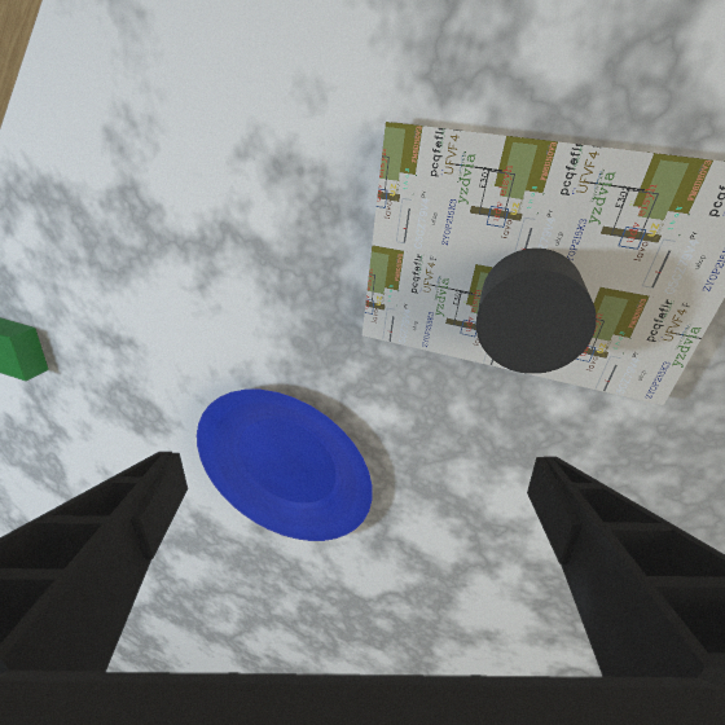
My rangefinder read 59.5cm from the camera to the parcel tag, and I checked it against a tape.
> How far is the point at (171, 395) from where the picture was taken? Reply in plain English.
It's about 39.4cm away.
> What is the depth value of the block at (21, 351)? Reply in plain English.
40cm from the camera.
